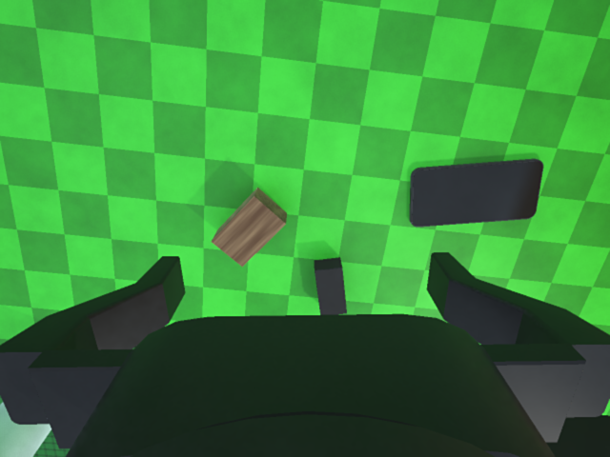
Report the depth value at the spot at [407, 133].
Relative to the camera, the spot at [407, 133] sits at a depth of 420 millimetres.

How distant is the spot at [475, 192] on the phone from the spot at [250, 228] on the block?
Measured point to point, the spot at [250, 228] on the block and the spot at [475, 192] on the phone are 265 millimetres apart.

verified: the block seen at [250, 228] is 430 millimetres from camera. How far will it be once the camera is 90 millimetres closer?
That would be 340 millimetres.

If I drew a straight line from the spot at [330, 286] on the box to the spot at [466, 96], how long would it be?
The distance from the spot at [330, 286] on the box to the spot at [466, 96] is 269 millimetres.

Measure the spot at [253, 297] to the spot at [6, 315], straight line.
The Euclidean distance from the spot at [253, 297] to the spot at [6, 315] measures 343 millimetres.

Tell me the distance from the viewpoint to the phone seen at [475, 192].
The camera sees the phone seen at [475, 192] at a depth of 446 millimetres.

